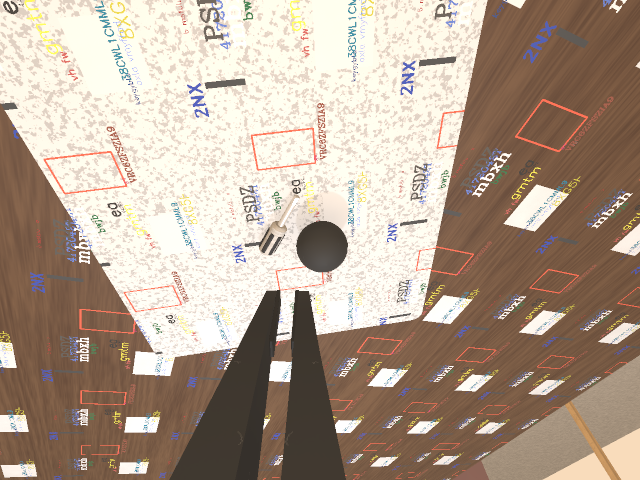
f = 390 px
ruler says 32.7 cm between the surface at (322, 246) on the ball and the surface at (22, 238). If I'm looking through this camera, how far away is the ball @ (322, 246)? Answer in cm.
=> It's 42.9 cm away.
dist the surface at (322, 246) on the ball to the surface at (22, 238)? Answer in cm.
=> 32.7 cm
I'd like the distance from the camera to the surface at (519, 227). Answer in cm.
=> It's 53.5 cm away.
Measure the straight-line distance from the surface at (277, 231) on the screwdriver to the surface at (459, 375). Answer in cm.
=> I get 56.8 cm.
